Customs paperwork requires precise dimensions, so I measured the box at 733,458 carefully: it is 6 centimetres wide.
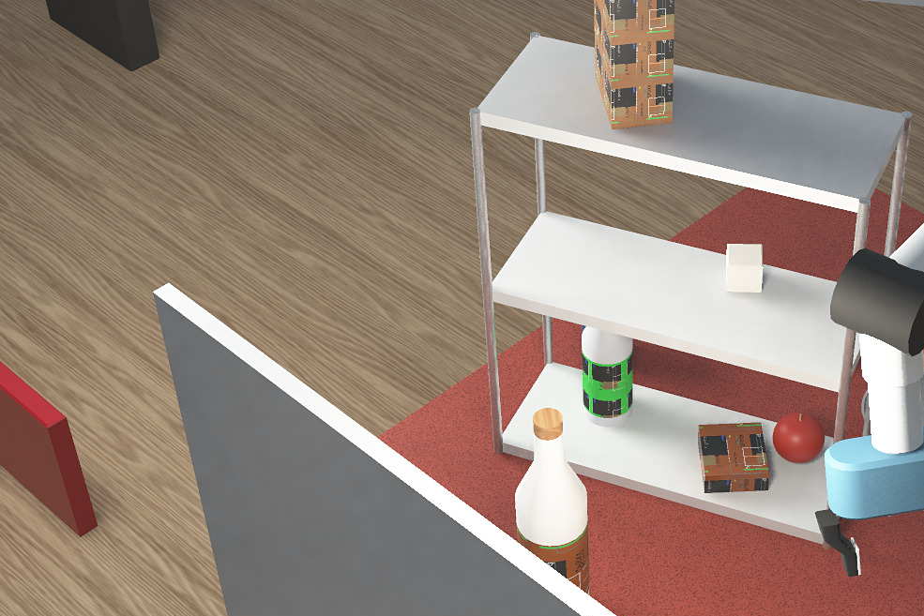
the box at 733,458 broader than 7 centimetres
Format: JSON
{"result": false}
